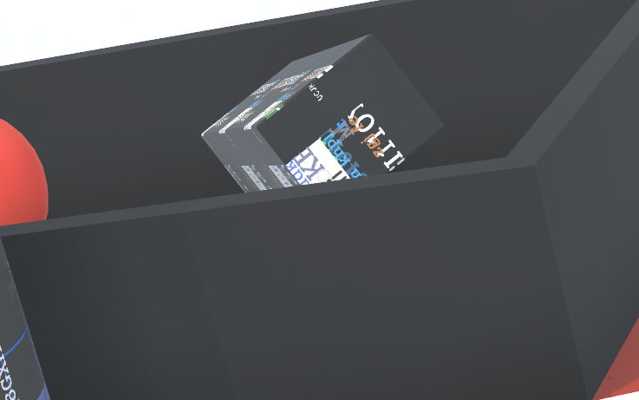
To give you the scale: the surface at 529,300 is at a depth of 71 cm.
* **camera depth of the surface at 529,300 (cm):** 71
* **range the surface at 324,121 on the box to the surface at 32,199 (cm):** 25.2
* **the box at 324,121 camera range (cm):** 78.8
